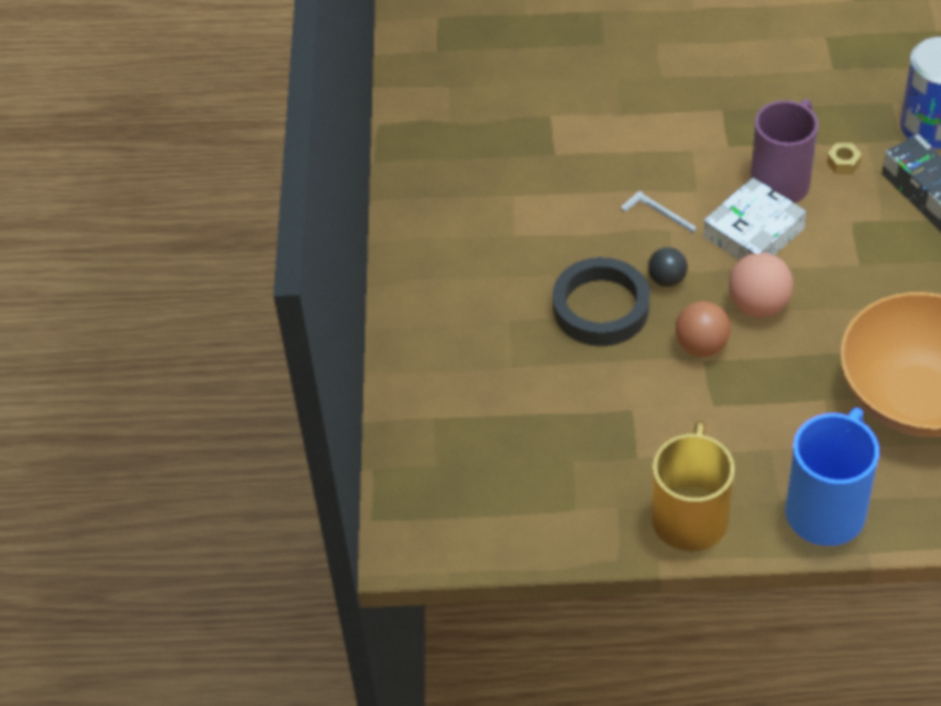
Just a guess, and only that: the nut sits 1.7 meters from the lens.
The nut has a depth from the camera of 2.11 meters.
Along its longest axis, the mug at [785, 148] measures 0.1 meters.
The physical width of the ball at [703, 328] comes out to 0.05 meters.
